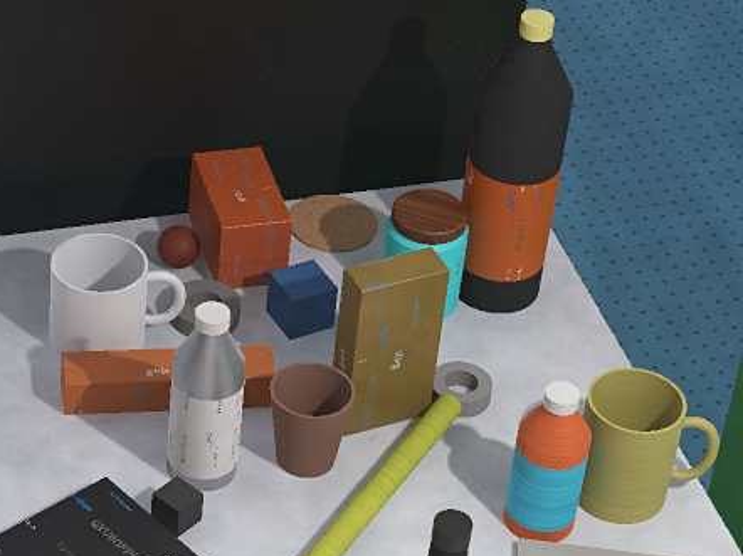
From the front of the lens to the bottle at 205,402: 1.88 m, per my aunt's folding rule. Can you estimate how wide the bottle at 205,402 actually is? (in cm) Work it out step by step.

Distance = 188.0 cm (your figure)
Endpoints: (172, 394), (241, 398)
Apparent size = √((241 − 172)² + (398 − 394)²) = 69 px
Focal length ≈ 2650 px
True size = distance × apparent size ÷ focal length = 188.0 × 69 ÷ 2650 = 4.9 cm
